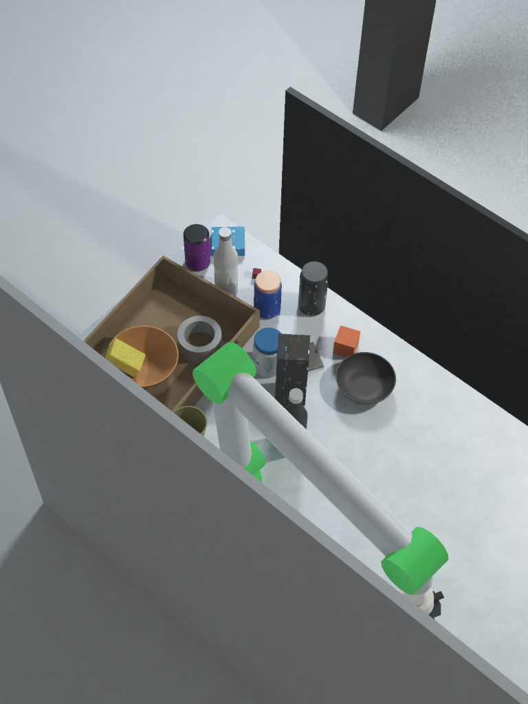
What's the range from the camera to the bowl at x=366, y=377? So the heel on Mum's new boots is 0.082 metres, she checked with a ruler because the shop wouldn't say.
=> Approx. 2.71 metres.
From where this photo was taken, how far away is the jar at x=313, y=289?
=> Approx. 2.71 metres.
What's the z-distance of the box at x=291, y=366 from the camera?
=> Approx. 2.51 metres.
